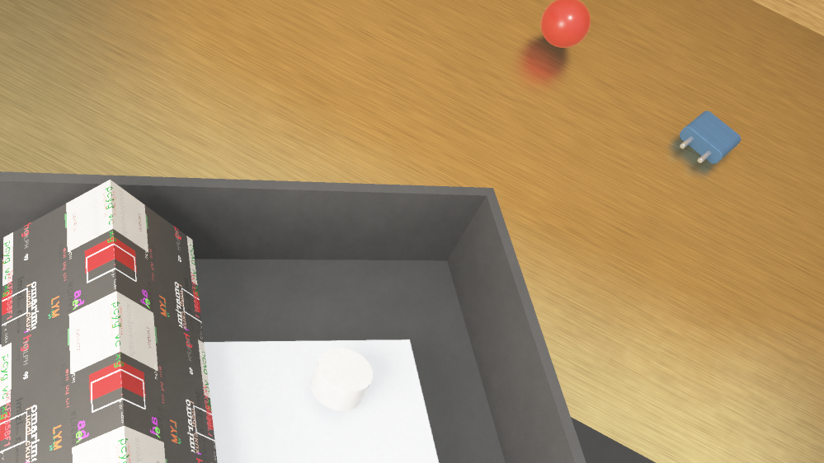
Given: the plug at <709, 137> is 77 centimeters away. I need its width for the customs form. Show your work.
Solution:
Distance from the camera = 77.0 cm (given)
Opposite edges: (689, 124), (726, 154)
Apparent size = √((726 − 689)² + (154 − 124)²) = 48 px
Focal length ≈ 910 px
Actual size = distance from the camera × apparent size ÷ focal length = 77.0 × 48 ÷ 910 = 4.1 cm
